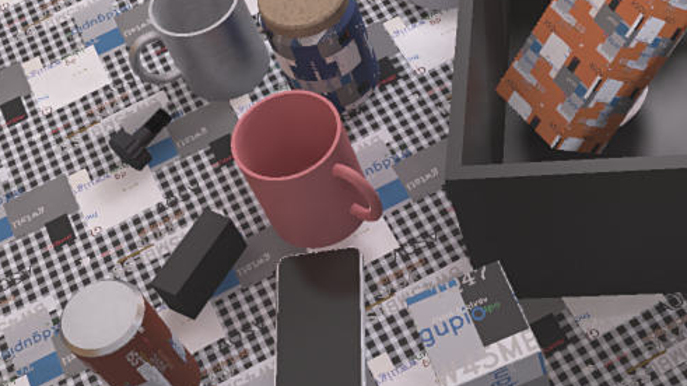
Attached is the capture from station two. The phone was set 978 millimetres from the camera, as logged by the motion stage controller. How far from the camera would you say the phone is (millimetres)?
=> That's given as 978 millimetres.
